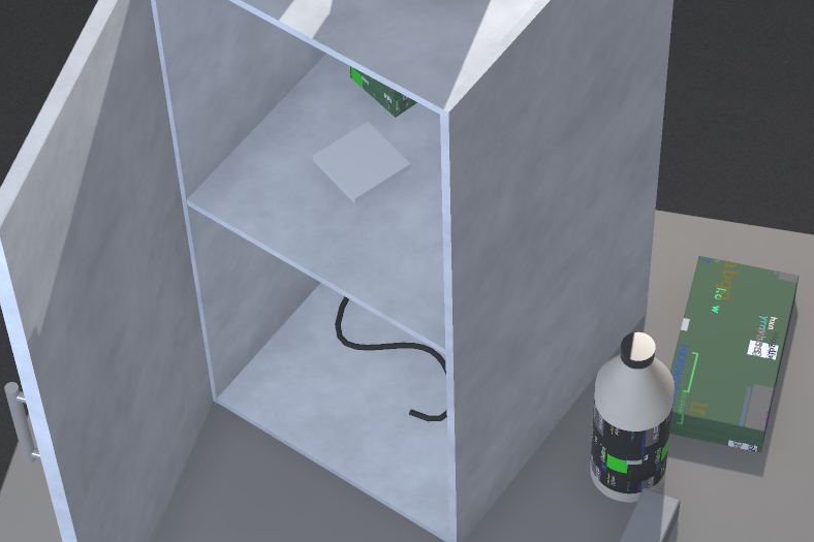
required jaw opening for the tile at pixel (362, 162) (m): 0.06
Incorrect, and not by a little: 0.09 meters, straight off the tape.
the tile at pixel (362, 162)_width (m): 0.09
